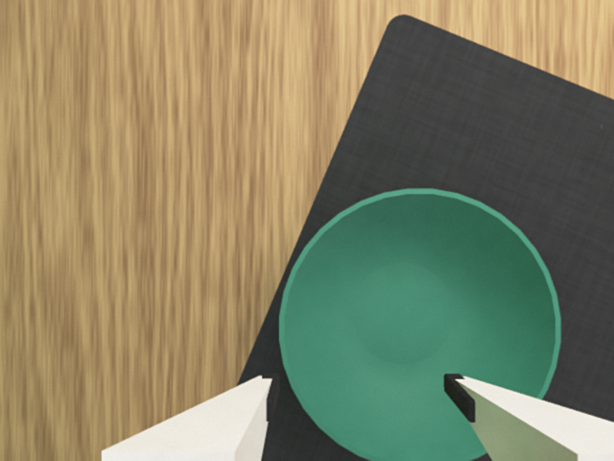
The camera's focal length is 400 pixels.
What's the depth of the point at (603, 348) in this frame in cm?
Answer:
approximately 27.8 cm
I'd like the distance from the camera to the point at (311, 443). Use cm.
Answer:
approximately 28 cm
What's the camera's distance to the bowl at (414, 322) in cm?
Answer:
approximately 27.5 cm
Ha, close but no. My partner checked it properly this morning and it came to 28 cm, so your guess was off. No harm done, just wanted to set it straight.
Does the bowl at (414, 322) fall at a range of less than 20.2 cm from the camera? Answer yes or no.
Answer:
no
